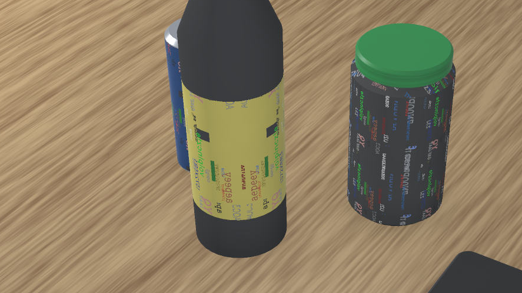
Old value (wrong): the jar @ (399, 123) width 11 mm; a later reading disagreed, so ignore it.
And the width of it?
around 79 mm
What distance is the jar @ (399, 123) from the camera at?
around 794 mm
